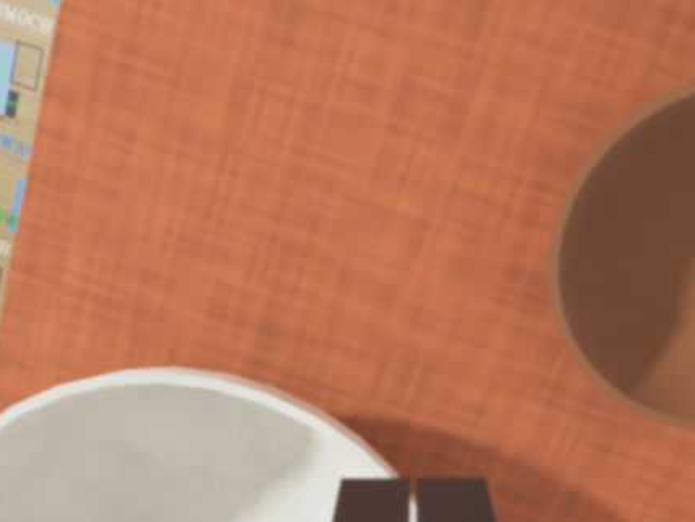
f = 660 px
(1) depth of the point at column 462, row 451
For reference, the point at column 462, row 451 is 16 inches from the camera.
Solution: 16 inches
